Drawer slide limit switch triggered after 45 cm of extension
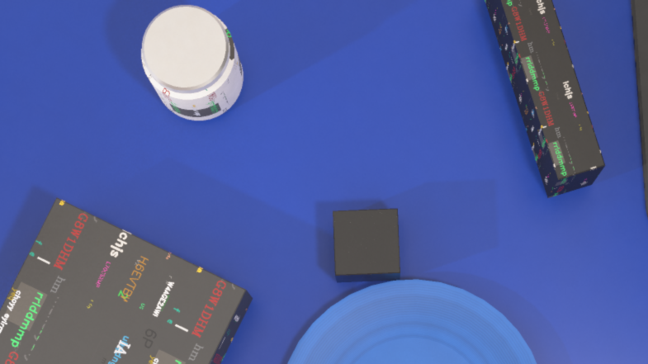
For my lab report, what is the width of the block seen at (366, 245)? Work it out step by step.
Depth ≈ 134.6 cm
Edges: (334, 246), (399, 244)
Size in pixels = √((399 − 334)² + (246 − 244)²) = 65 px
Focal length ≈ 1750 px
True size = depth × size in pixels / focal length = 134.6 × 65 / 1750 = 5.0 cm
